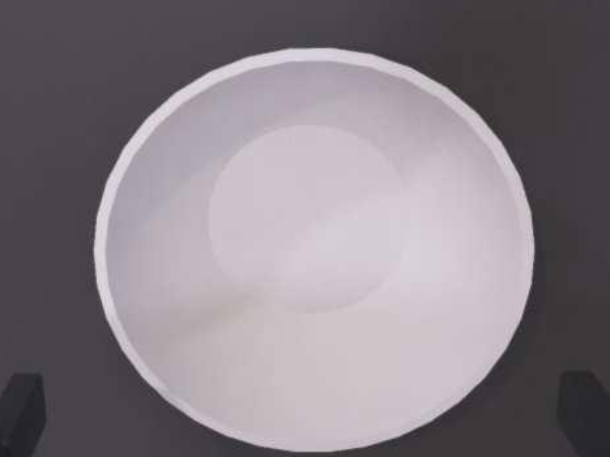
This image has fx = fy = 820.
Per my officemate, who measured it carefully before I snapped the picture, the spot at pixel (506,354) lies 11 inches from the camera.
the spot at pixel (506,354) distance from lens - 11 inches
